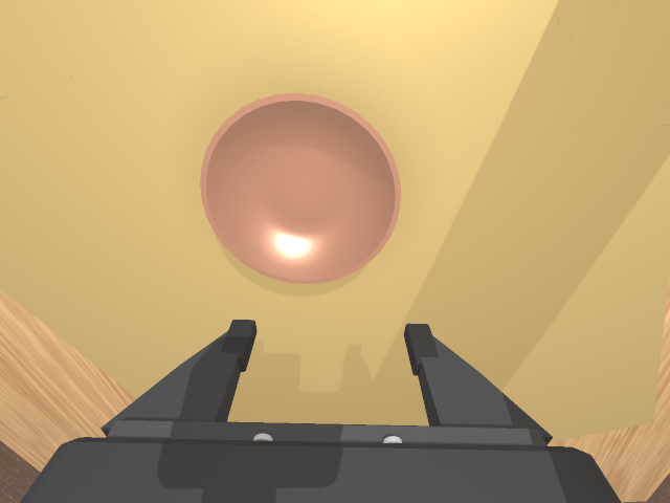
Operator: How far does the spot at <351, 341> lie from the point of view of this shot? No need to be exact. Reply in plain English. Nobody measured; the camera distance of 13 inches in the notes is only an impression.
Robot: Around 10 inches.
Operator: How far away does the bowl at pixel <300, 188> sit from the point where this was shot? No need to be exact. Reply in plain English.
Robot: Around 7 inches.
